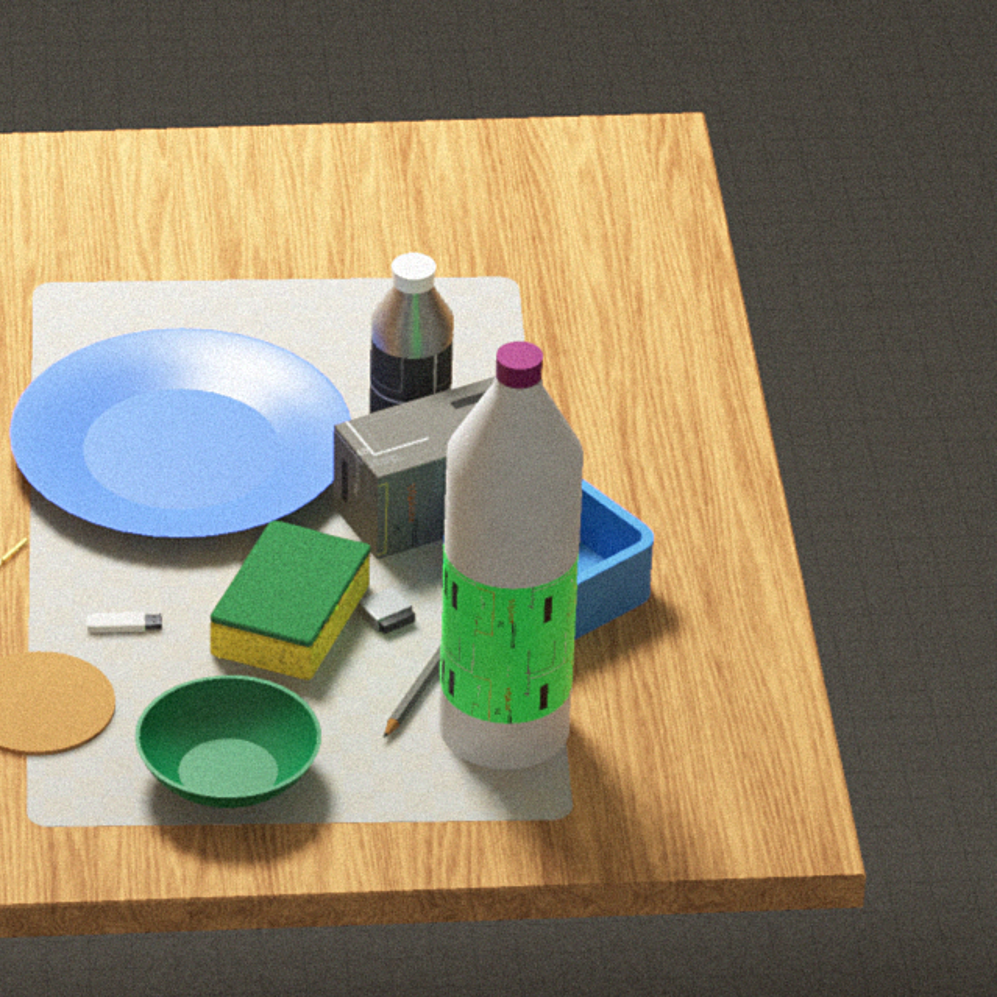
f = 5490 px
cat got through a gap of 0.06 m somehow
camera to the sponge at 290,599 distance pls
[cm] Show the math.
Actual span: about 8.1 cm
Edge pixels: (241, 569), (340, 631)
Span in the image = sqrt((340 - 241)^2 + (631 - 569)^2) = 117 px
Depth = focal length * actual span / span in the image = 5490 * 8.1 / 117 = 380.1 cm
